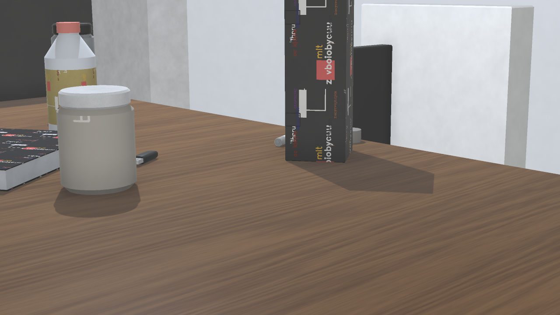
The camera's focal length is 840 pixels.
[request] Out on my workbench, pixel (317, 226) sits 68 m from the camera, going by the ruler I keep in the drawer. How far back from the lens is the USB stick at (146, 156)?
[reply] 92cm
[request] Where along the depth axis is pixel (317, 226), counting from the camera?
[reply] About 68cm, going by the photo. Is 68 m a typo?
